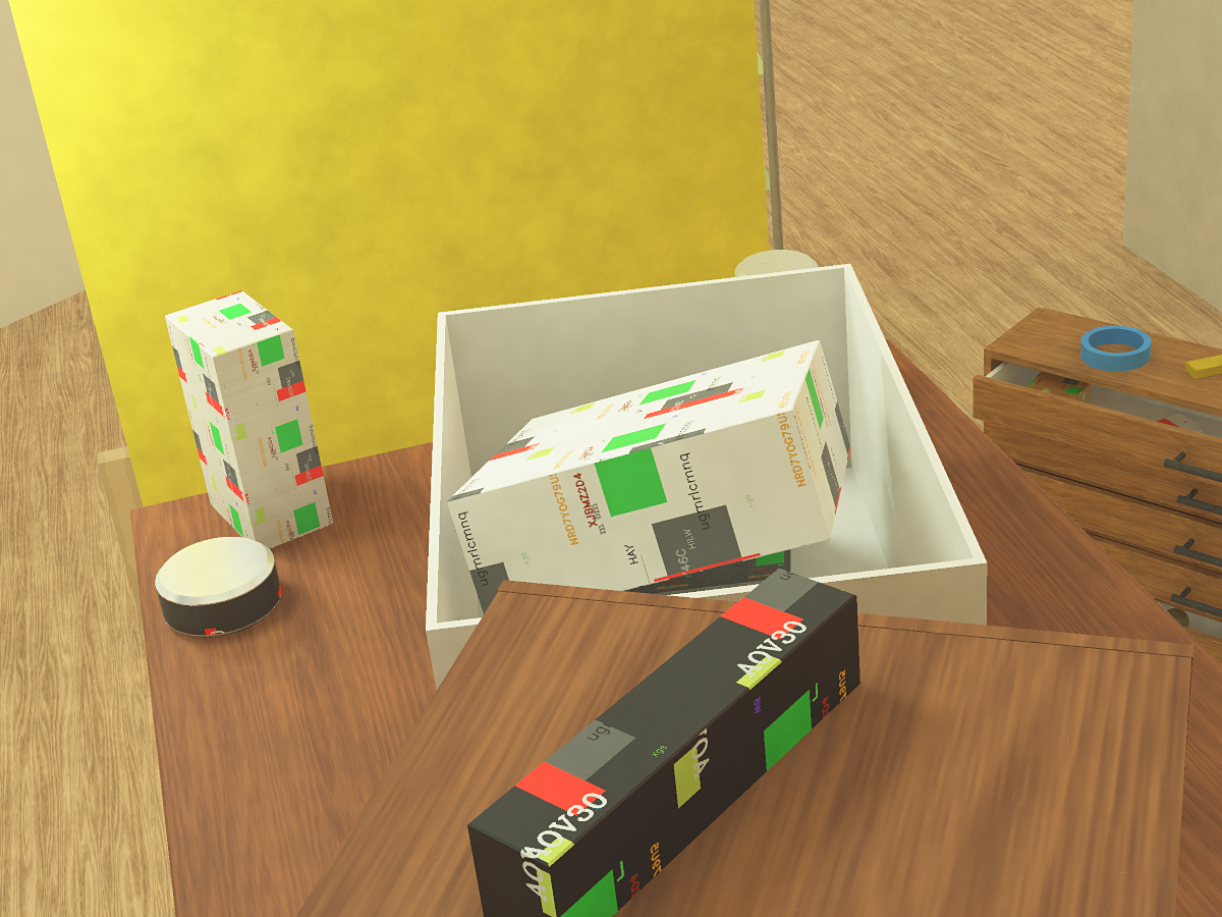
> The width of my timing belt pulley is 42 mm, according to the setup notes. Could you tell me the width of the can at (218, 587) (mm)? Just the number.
82
